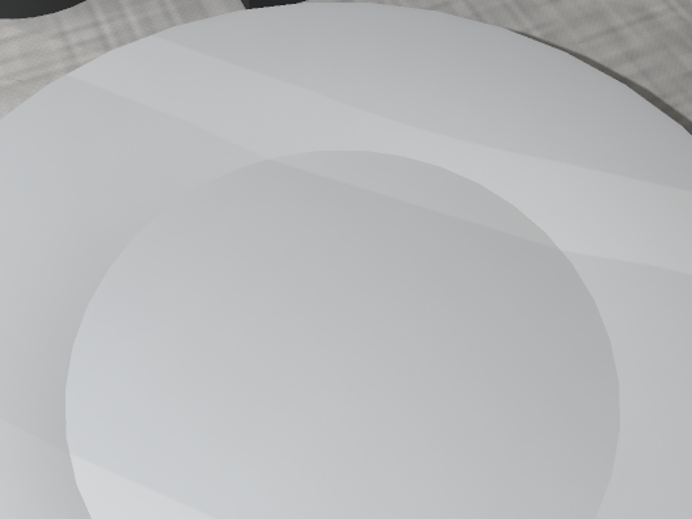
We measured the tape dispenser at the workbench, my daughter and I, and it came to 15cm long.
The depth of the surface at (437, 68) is 24.1cm.
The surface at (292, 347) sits 20cm from the camera.
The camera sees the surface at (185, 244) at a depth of 21.6cm.
